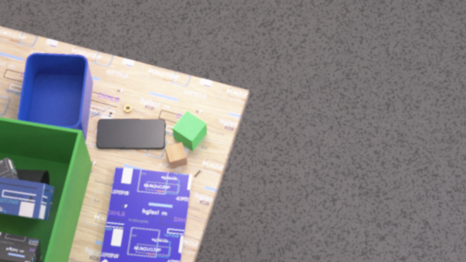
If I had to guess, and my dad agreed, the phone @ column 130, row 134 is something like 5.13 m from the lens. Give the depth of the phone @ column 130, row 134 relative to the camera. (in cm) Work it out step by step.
Physical size ≈ 7.0 cm
Edge pixels: (130, 118), (130, 149)
Size in the image = 149 - 118 = 31 px
Focal length ≈ 1090 px
Distance from the camera = focal length × physical size / size in the image = 1090 × 7.0 / 31 = 246.1 cm
